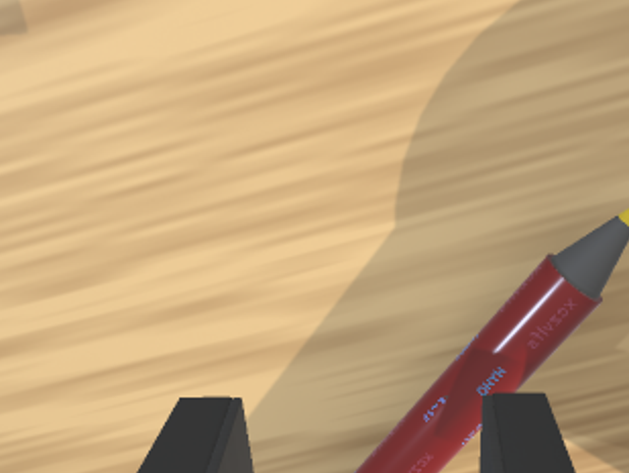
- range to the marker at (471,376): 164 millimeters
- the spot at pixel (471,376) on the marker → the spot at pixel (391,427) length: 35 millimeters
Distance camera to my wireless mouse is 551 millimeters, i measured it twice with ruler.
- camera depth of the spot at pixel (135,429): 196 millimeters
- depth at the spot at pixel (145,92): 158 millimeters
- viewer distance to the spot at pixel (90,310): 182 millimeters
